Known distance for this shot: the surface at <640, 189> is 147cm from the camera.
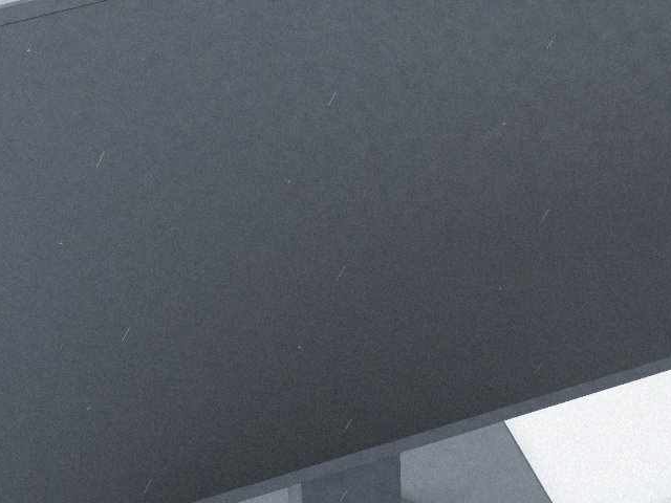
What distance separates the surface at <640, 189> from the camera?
147cm

